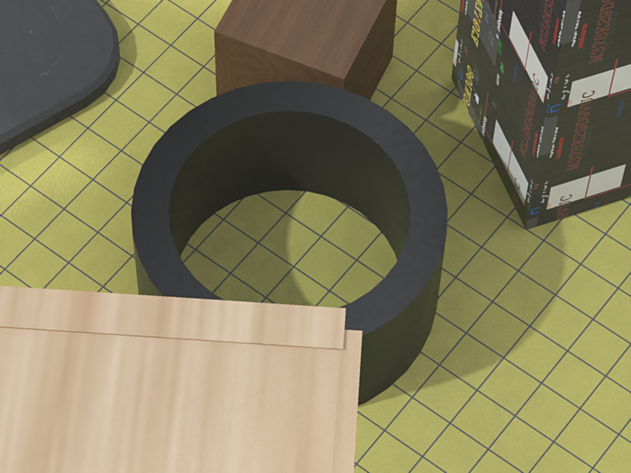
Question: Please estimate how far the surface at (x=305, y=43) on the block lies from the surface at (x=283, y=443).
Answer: Roughly 32.9 cm in a straight line.

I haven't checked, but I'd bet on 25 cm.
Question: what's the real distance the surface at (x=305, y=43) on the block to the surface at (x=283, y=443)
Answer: Close to 32.9 cm.

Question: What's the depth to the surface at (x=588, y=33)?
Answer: I'd say 65.8 cm.

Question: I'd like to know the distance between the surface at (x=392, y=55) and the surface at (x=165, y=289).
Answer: Close to 15 cm.

